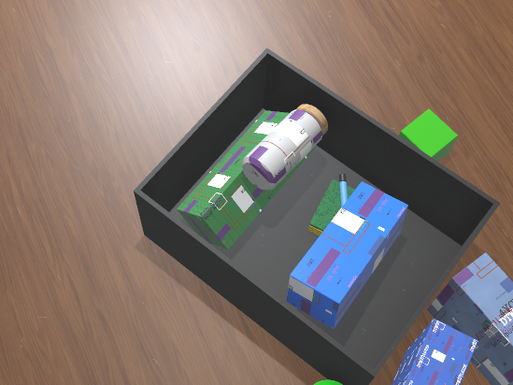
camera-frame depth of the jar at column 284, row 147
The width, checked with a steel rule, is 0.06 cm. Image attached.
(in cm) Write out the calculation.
0.06 cm can't be right, so I'll go by the picture.
Real size ≈ 5.9 cm
Edges: (270, 132), (299, 161)
Size in the image = √((299 - 270)² + (161 - 132)²) = 41 px
Focal length ≈ 830 px
Distance = focal length × real size / size in the image = 830 × 5.9 / 41 = 119.4 cm
